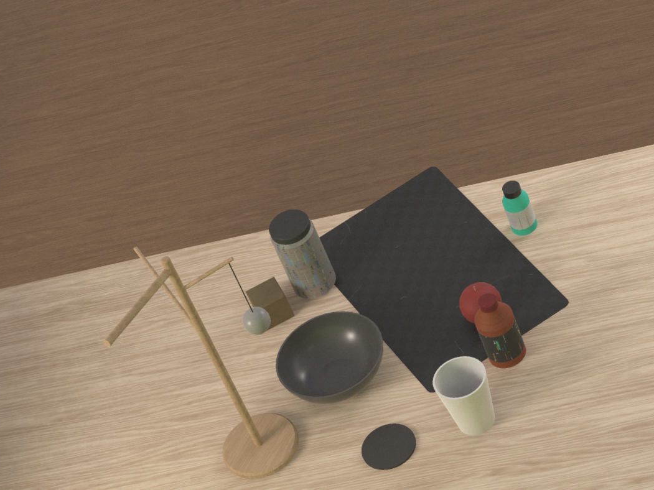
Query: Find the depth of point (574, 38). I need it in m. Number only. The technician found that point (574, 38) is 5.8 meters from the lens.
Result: 5.8
